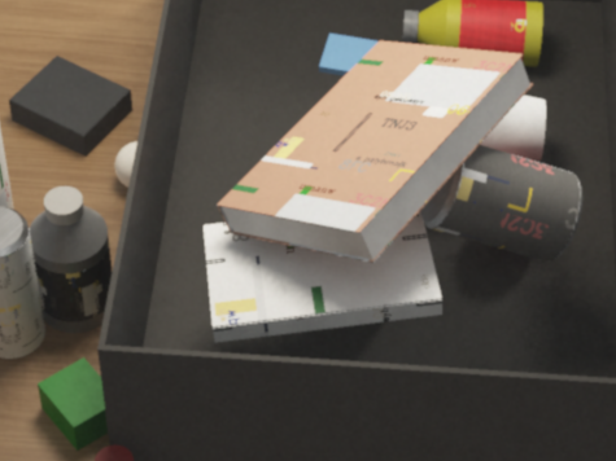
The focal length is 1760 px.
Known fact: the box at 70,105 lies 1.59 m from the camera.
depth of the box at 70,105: 1.59 m
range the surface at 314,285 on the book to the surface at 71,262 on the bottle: 0.2 m
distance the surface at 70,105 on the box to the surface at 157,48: 0.19 m
